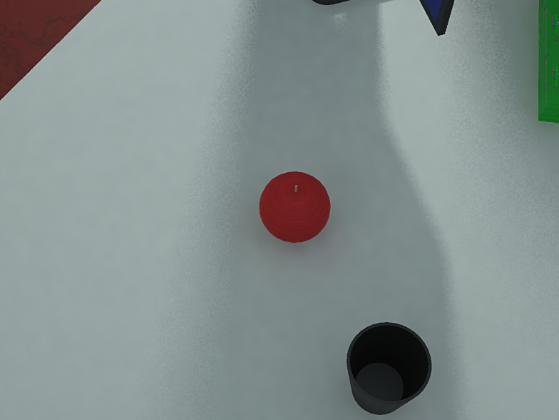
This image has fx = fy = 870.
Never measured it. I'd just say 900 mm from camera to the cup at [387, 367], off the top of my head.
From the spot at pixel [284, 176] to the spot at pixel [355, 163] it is 115 mm.
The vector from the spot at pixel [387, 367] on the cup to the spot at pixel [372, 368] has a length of 15 mm.
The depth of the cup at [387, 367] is 858 mm.
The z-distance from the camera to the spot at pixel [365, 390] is 847 mm.
